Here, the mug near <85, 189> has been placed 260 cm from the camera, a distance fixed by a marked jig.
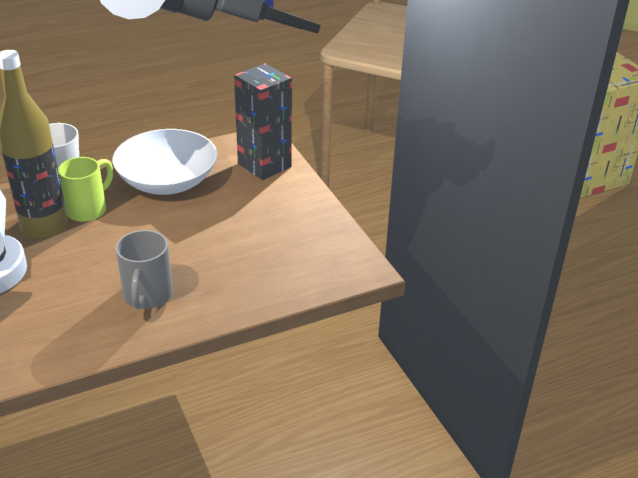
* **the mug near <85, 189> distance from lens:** 260 cm
